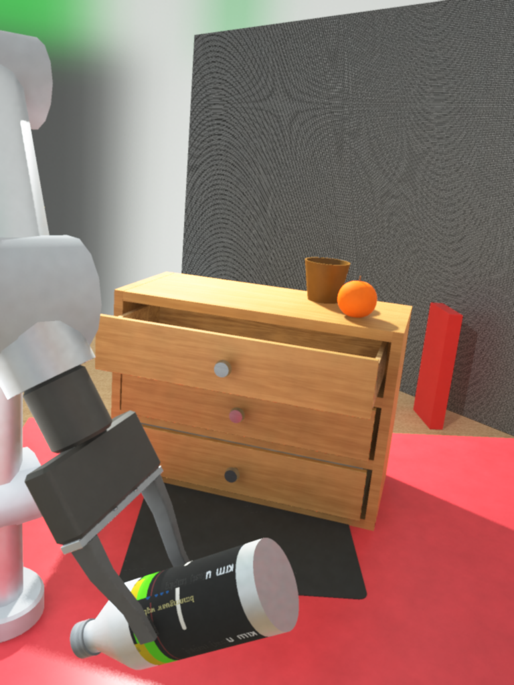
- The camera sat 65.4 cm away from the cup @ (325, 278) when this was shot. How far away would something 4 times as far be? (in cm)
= 261.6
